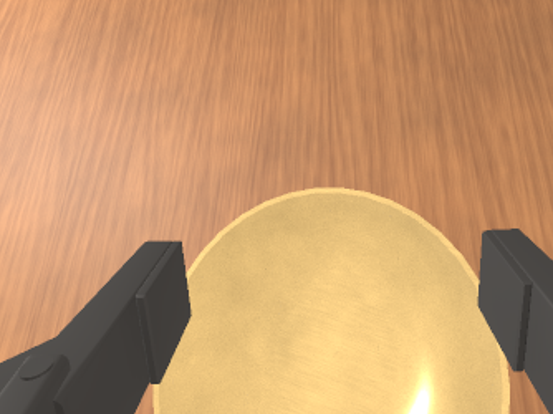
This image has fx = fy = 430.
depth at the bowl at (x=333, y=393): 25.3 centimetres.
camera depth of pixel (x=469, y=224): 25.4 centimetres.
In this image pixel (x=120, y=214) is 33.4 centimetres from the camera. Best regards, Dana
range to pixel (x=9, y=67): 41.9 centimetres.
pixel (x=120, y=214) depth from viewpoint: 33.4 centimetres.
